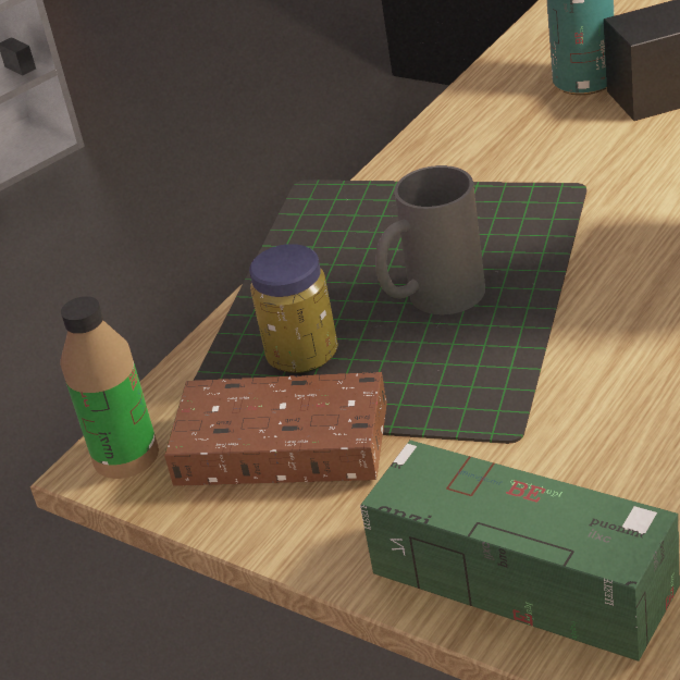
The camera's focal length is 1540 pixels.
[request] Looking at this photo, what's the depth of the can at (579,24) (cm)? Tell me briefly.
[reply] The can at (579,24) sits 153.9 centimeters from the camera.
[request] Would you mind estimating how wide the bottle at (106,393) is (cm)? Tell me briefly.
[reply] The physical width of the bottle at (106,393) comes out to 5.4 centimeters.
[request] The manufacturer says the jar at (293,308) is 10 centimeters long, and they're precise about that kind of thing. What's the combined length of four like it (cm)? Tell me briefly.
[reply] That comes to 40 centimeters.
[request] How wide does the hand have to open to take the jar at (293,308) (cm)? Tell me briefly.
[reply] Width-wise, the jar at (293,308) comes in at 5.7 centimeters.
